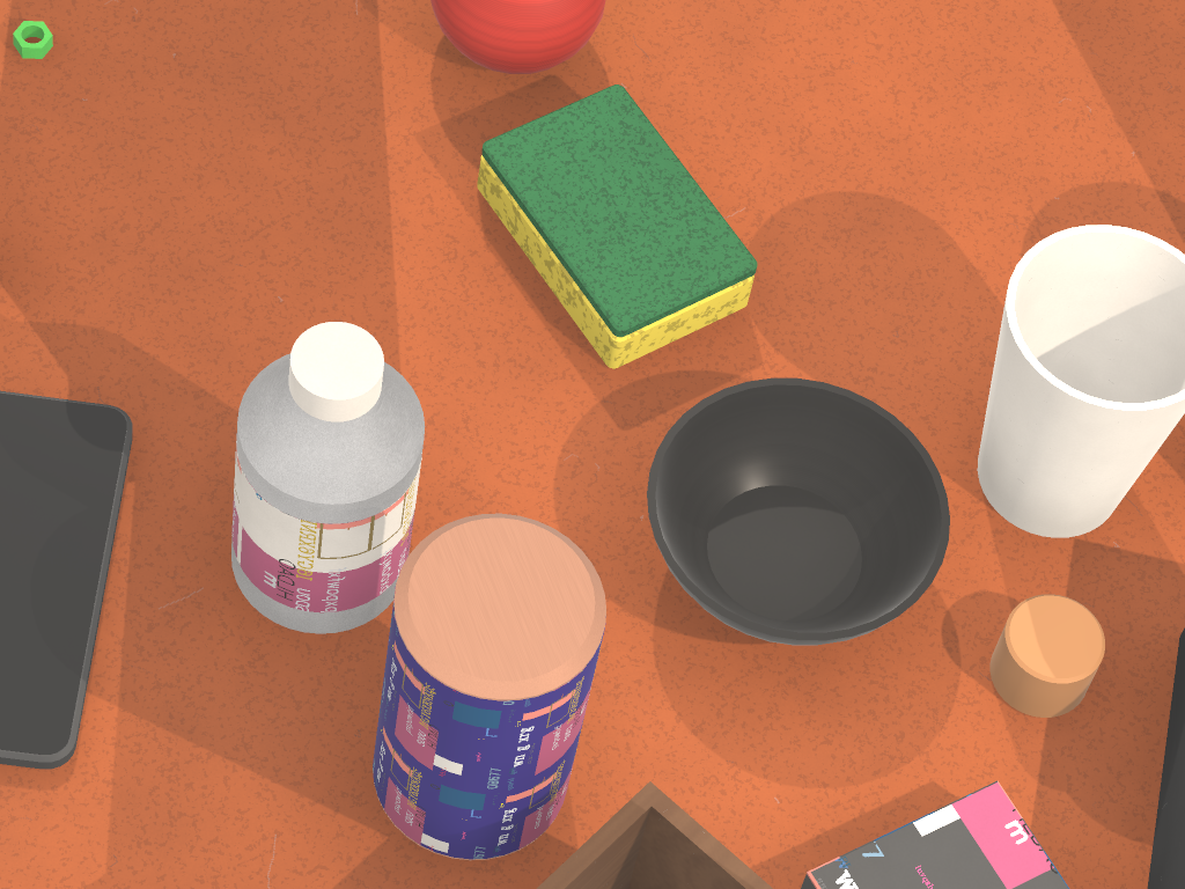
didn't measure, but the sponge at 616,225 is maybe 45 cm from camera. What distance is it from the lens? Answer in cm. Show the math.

True span ≈ 9.9 cm
Opposite edges: (539, 118), (694, 330)
Span in pixels = √((694 − 539)² + (330 − 118)²) = 263 px
Focal length ≈ 3490 px
Depth = focal length × true span ÷ span in pixels = 3490 × 9.9 ÷ 263 = 131.4 cm
